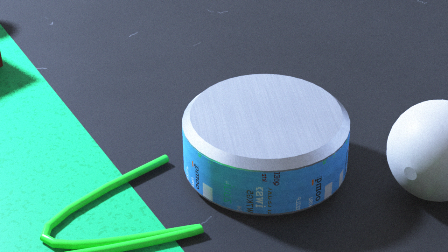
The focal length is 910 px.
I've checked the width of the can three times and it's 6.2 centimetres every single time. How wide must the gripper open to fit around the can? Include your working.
Actual size = 6.2 cm (as stated)
So the width is 6.2 cm.
